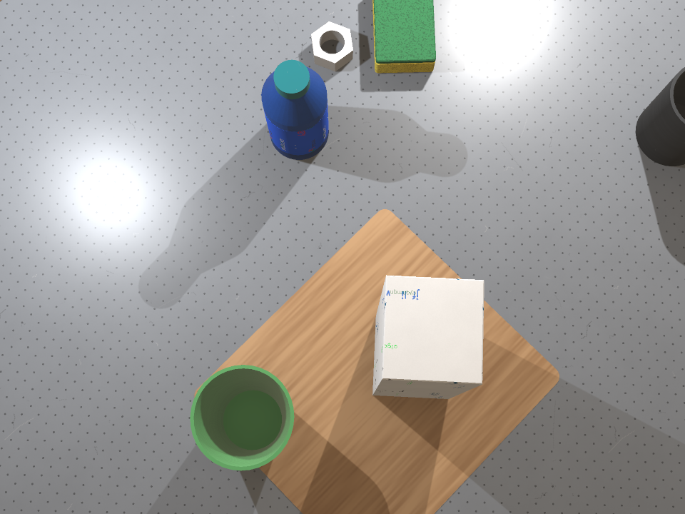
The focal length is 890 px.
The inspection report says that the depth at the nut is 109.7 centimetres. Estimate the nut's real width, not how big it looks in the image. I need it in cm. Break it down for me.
Depth ~ 109.7 cm (from the question)
Edges: (312, 49), (351, 43)
Size in the image = sqrt((351 - 312)**2 + (49 - 43)**2) = 39 px
Actual size = depth * size in the image / focal length = 109.7 * 39 / 890 = 4.8 cm
